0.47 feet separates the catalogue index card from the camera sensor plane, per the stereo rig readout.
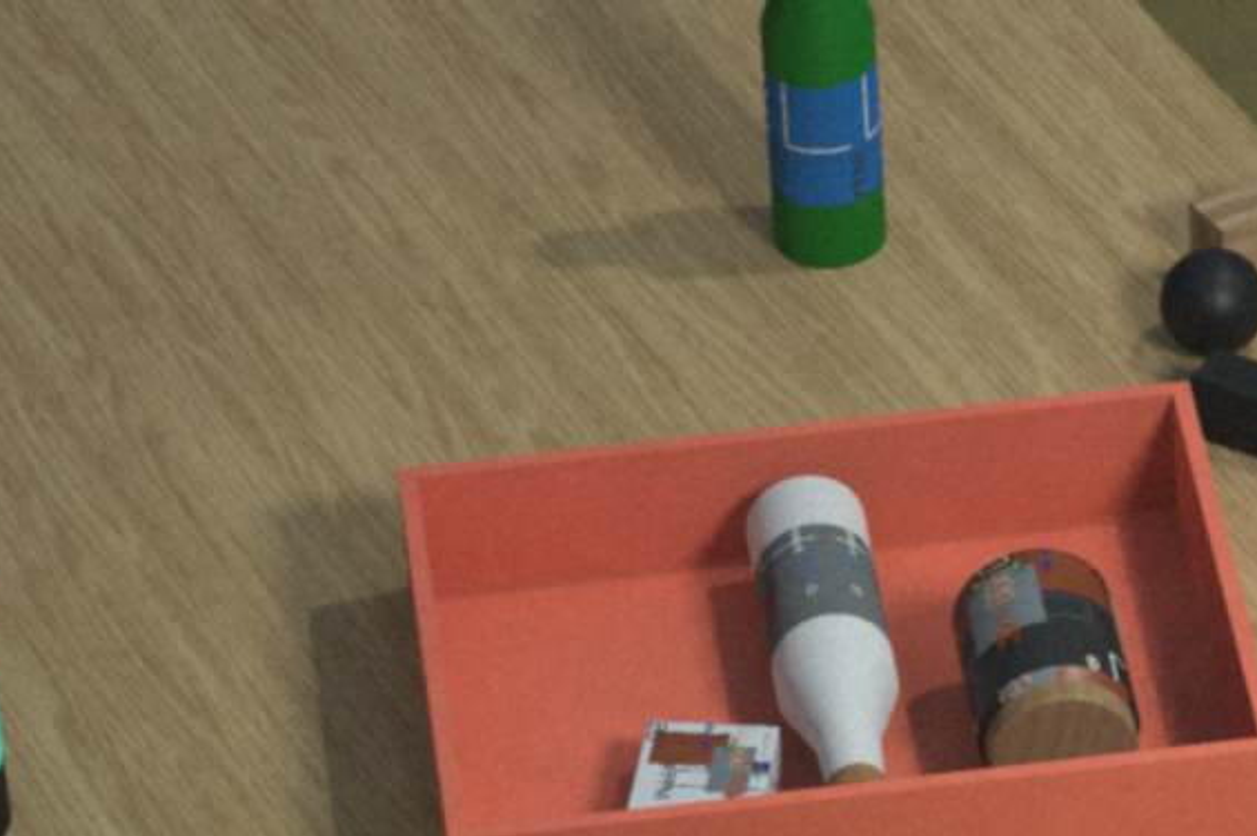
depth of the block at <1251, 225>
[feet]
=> Approximately 15.4 feet.
